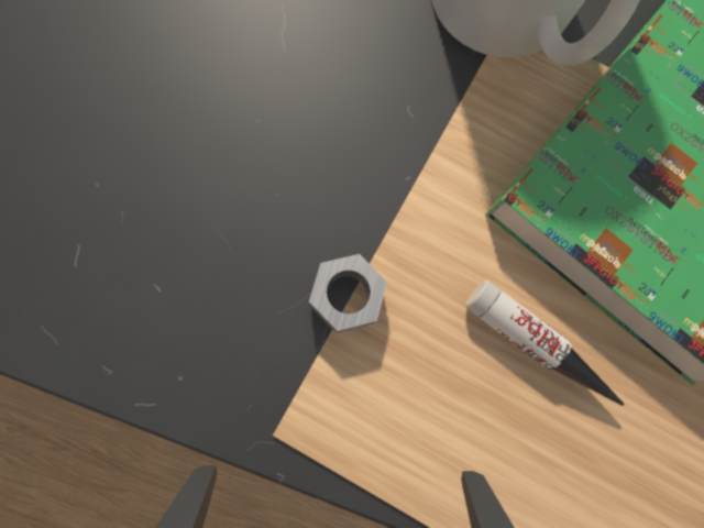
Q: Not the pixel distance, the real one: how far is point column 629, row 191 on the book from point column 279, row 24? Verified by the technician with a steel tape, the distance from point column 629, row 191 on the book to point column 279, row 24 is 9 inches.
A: 9 inches
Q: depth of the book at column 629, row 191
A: 9.9 inches
